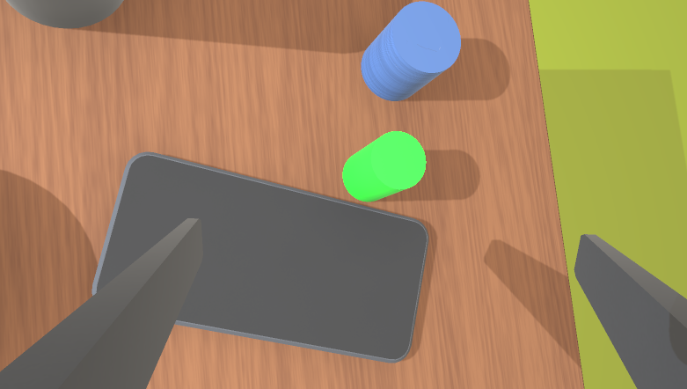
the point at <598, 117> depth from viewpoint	1189 millimetres
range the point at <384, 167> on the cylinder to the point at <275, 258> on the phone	67 millimetres
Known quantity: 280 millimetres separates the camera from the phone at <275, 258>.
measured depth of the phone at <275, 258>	280 millimetres
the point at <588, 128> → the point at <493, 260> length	976 millimetres
